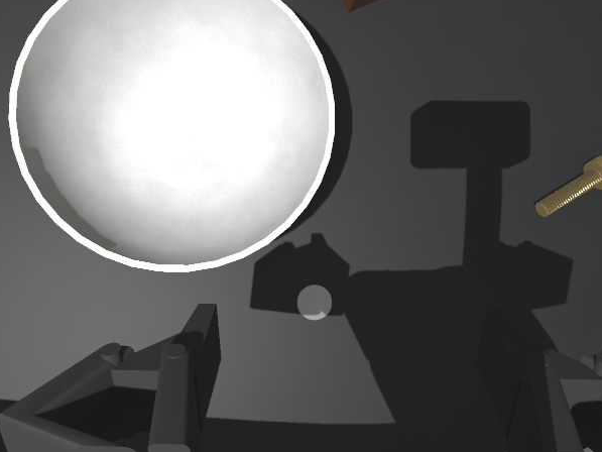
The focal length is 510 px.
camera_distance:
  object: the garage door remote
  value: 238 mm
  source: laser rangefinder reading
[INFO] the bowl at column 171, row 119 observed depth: 282 mm.
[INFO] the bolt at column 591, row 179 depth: 299 mm.
